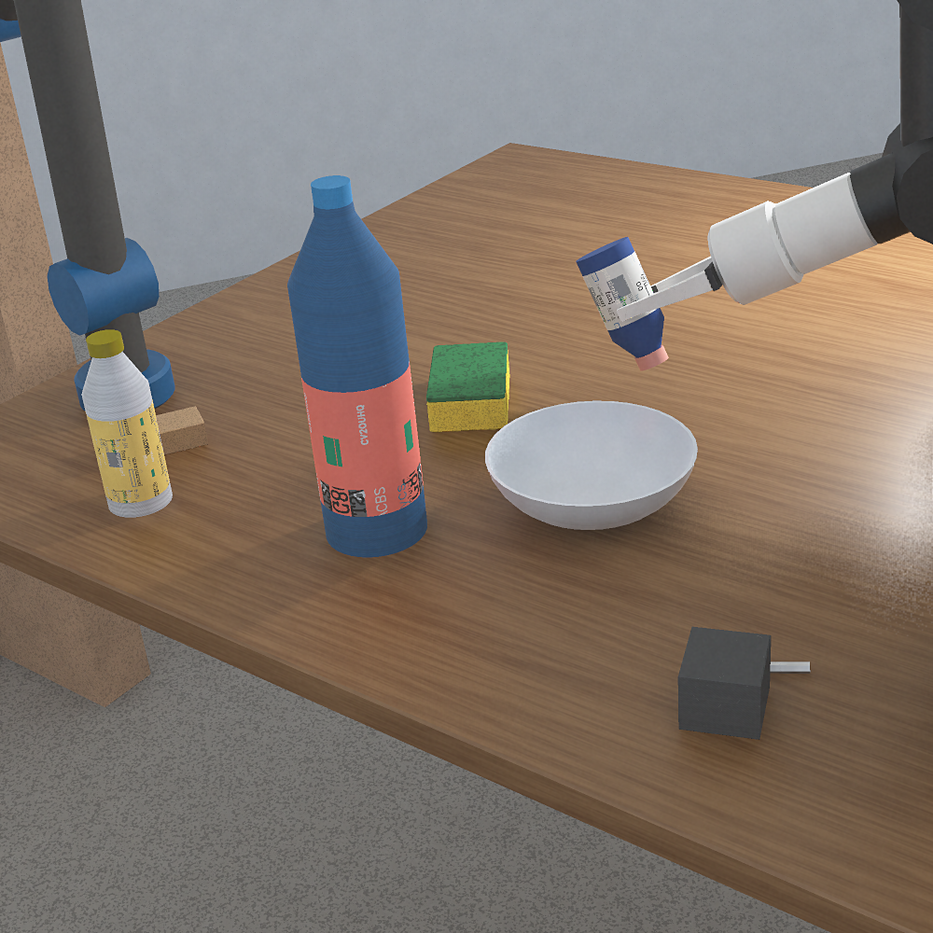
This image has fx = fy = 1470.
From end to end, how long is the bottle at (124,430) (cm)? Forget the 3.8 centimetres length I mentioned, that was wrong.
Looks like 17 centimetres.
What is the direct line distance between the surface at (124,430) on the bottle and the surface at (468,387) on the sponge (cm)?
32.6 centimetres or so.
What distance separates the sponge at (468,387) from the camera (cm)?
I'd say 139.5 centimetres.
